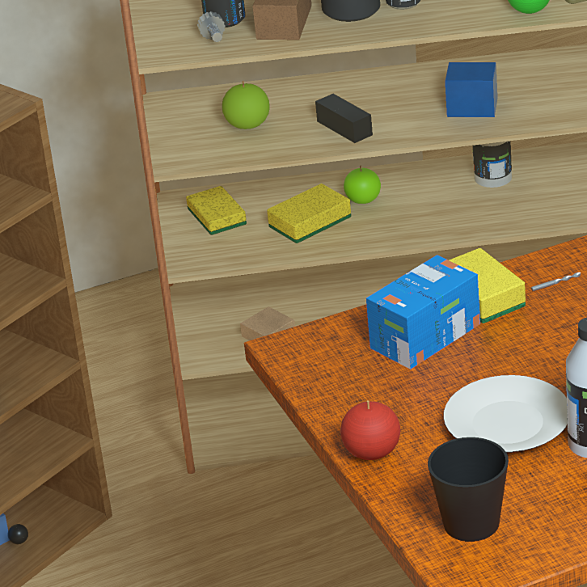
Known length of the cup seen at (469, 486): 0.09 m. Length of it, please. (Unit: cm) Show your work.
True size = 9.0 cm (as stated)
Answer: 9.0 cm
